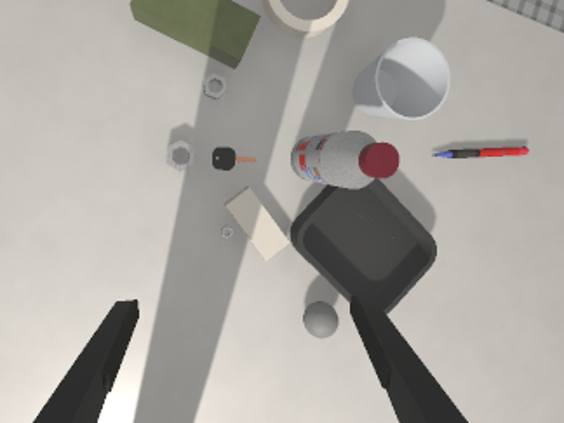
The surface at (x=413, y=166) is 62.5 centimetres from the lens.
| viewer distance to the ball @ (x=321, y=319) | 56.6 centimetres |
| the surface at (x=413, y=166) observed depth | 62.5 centimetres |
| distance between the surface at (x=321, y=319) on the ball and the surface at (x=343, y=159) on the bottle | 25.5 centimetres |
